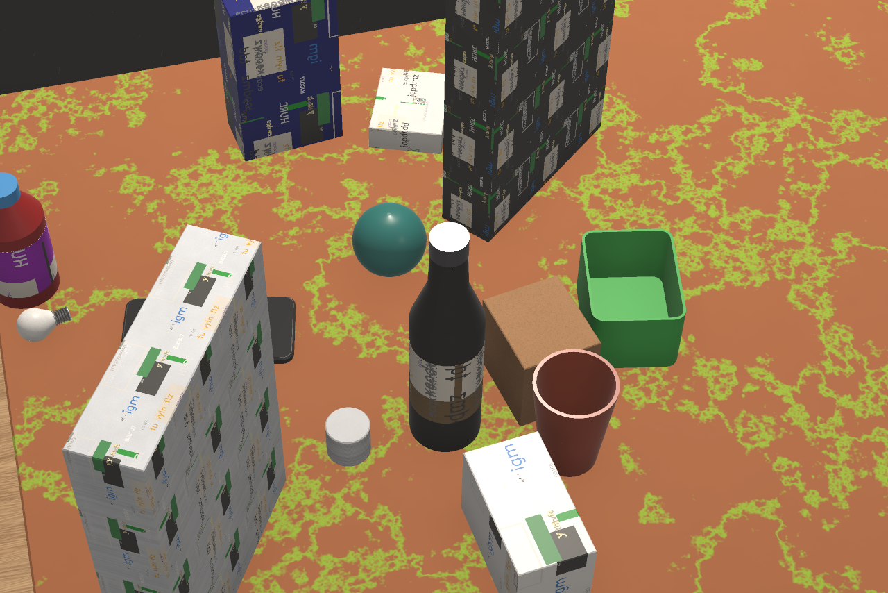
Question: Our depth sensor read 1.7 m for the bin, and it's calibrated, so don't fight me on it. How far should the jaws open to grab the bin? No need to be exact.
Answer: The physical width of the bin comes out to 0.1 m.

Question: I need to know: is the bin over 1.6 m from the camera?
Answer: Yep

